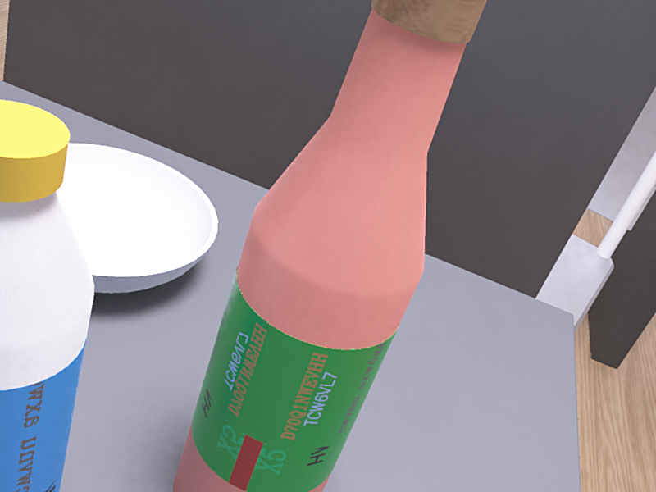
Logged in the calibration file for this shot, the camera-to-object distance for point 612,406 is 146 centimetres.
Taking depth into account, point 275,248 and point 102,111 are 44 centimetres apart.
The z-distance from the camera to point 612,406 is 146 centimetres.
